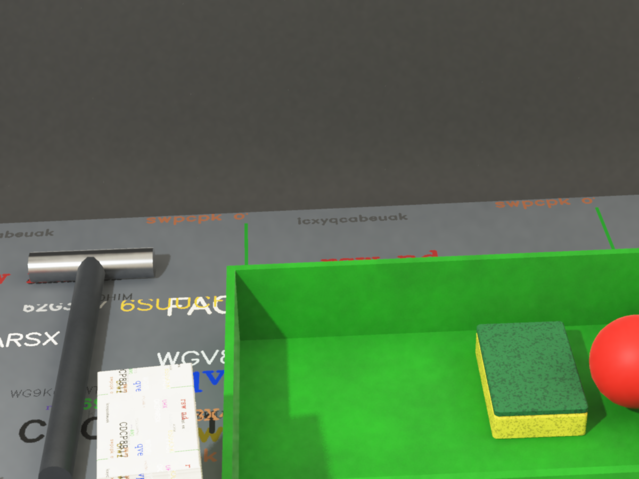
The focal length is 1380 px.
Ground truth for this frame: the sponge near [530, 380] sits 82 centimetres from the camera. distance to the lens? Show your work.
Depth = 82.0 cm (your figure)
Answer: 82.0 cm
